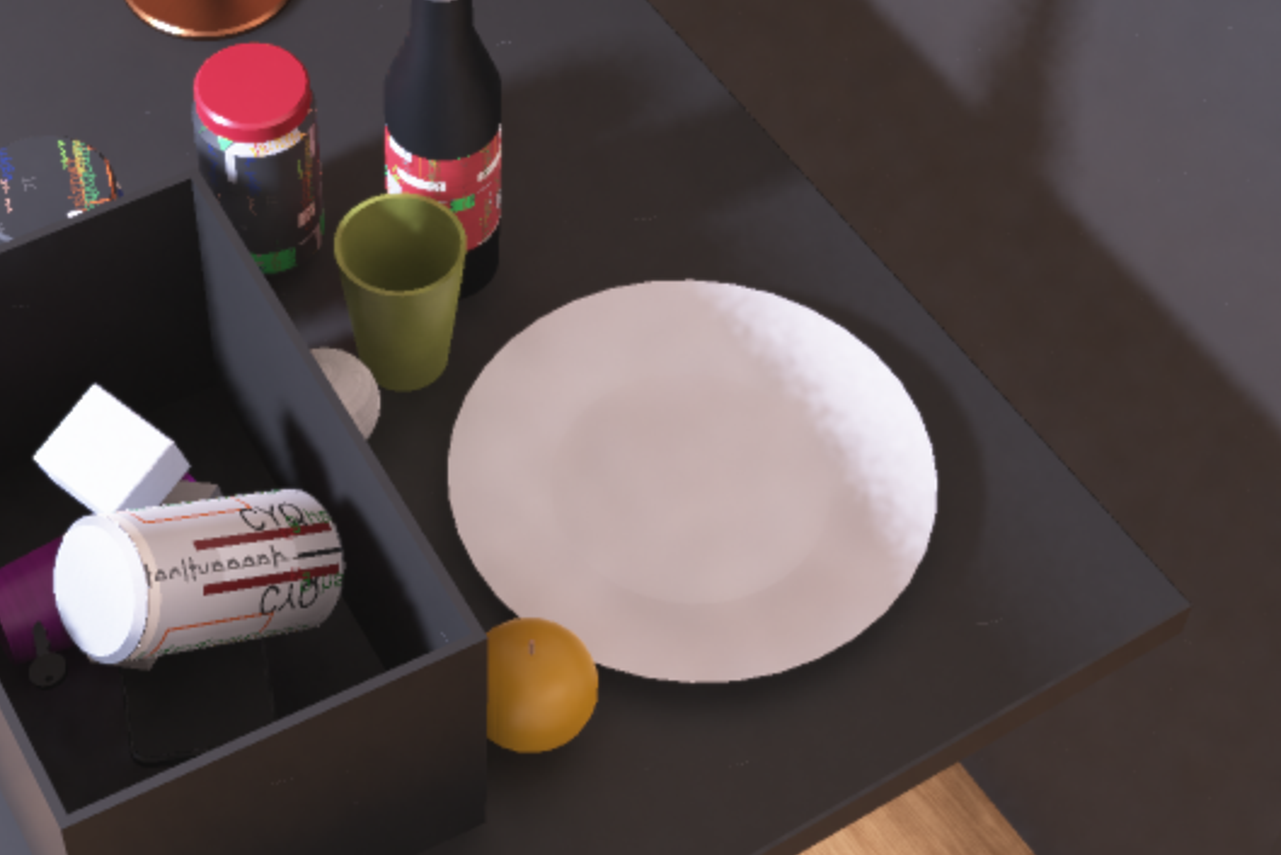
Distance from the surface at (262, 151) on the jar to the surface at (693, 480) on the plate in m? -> 0.28 metres
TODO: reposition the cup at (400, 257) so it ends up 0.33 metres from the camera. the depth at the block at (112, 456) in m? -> 1.32 metres
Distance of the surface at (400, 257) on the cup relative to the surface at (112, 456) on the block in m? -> 0.25 metres
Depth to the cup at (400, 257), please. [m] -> 1.5 metres
